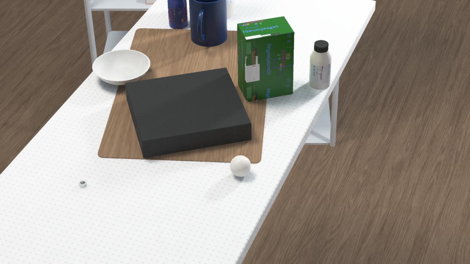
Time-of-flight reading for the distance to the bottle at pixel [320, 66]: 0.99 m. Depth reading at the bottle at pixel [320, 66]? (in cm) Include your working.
Distance ~ 99.0 cm, as given
So the depth is 99.0 cm.
